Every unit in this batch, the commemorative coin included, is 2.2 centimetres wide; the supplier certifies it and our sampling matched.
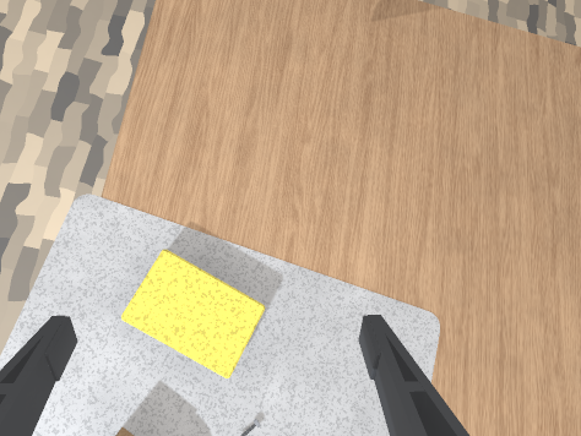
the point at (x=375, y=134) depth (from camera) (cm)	48
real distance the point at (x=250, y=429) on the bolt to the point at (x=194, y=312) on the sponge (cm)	12
